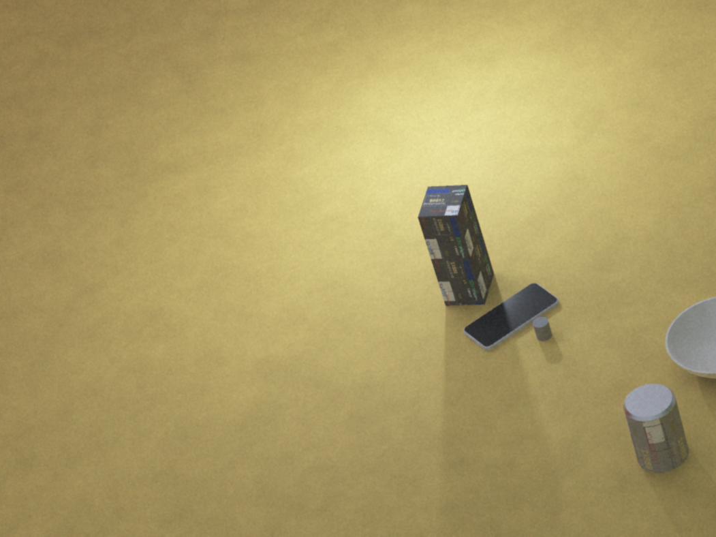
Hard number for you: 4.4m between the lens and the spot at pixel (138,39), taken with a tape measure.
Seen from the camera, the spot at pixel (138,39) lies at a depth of 4.4m.
